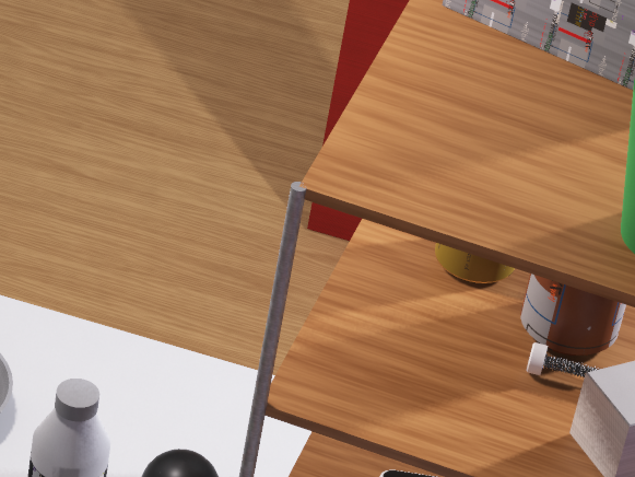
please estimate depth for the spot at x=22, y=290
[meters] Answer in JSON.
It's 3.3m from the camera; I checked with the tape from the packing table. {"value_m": 3.3}
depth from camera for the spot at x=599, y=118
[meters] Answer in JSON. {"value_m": 1.76}
